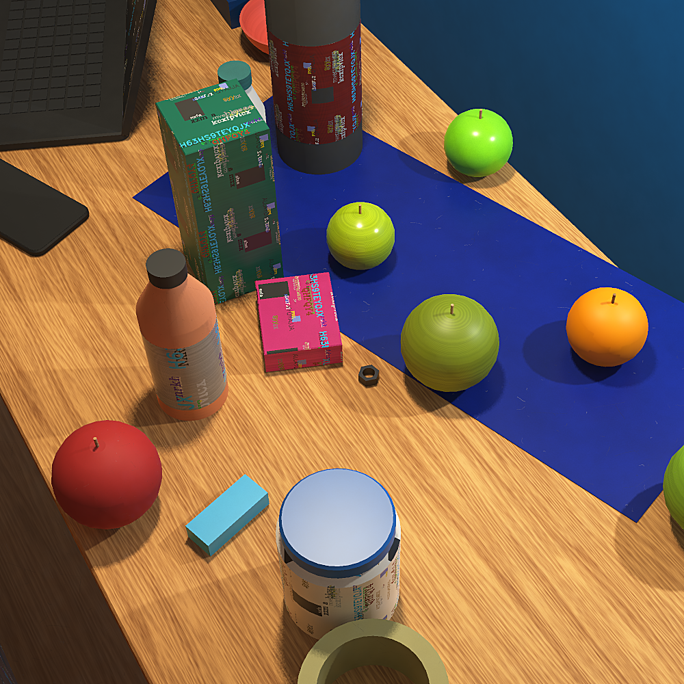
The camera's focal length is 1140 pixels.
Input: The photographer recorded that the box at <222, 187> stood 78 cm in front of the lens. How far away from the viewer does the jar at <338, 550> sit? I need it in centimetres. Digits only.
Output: 62.3
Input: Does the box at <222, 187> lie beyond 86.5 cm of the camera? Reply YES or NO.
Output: NO
